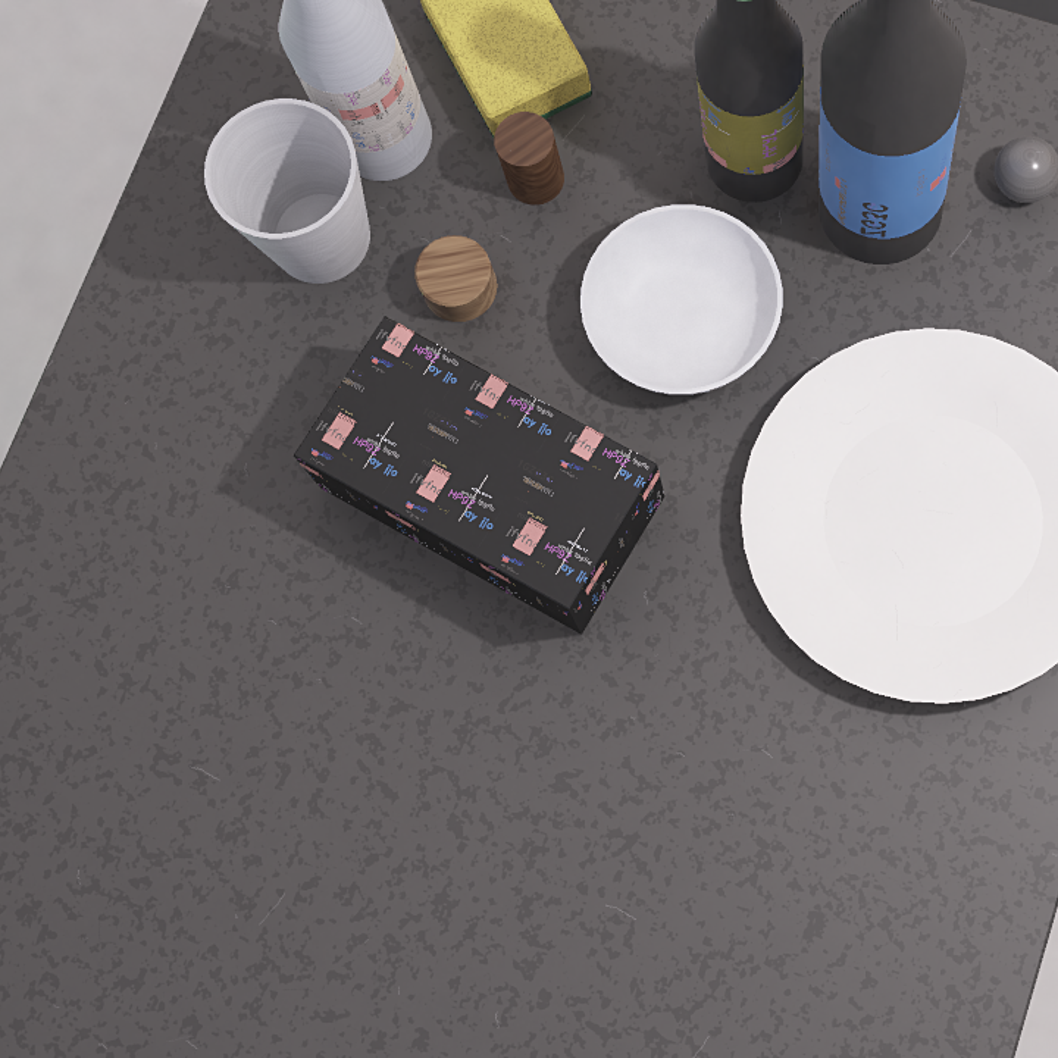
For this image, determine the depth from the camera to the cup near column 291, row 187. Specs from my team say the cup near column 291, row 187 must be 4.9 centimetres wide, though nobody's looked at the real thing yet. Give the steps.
Real size ≈ 10.4 cm
Edge pixels: (227, 123), (368, 243)
Size in the image = √((368 − 227)² + (243 − 123)²) = 185 px
Focal length ≈ 2010 px
Distance from the camera = focal length × real size ÷ size in the image = 2010 × 10.4 ÷ 185 = 113.0 cm
